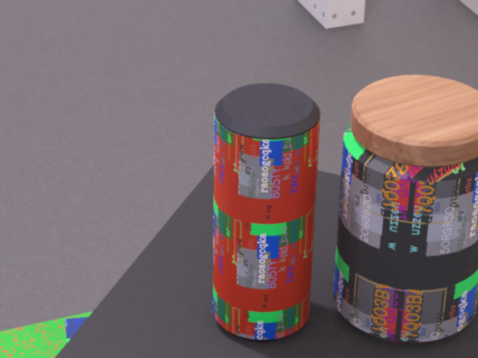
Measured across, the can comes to 52 millimetres.
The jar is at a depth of 694 millimetres.
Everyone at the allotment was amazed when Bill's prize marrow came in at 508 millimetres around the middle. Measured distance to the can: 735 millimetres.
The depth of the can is 735 millimetres.
